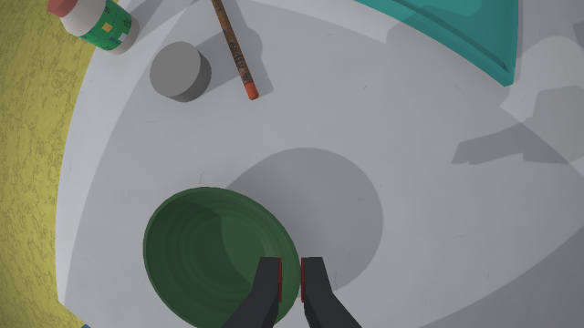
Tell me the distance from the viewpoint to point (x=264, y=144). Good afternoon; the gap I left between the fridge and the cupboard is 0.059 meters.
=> 0.201 meters.
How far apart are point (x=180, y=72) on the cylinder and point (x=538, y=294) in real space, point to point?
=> 0.49 meters.
